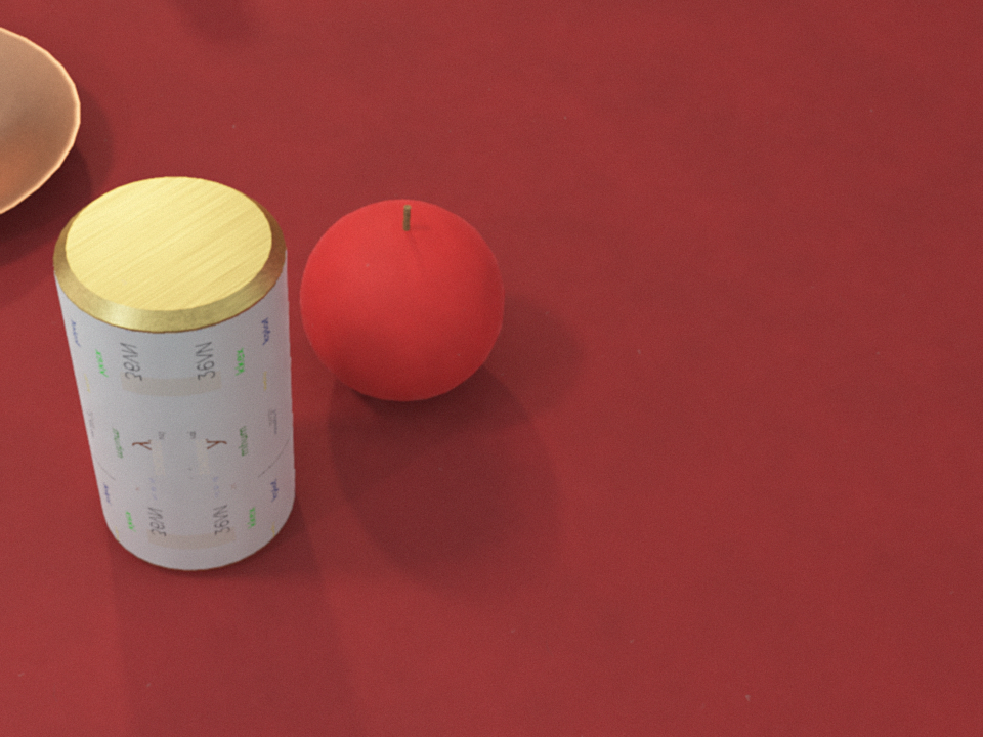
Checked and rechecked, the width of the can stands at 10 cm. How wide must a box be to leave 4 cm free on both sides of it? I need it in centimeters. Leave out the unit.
18
